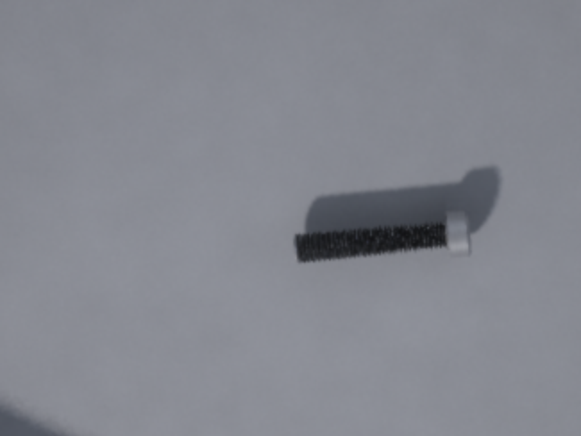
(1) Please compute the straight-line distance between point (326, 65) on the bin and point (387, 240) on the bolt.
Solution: 4.6 cm
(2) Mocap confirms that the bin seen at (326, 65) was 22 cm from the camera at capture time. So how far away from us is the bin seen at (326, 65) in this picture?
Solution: 22 cm
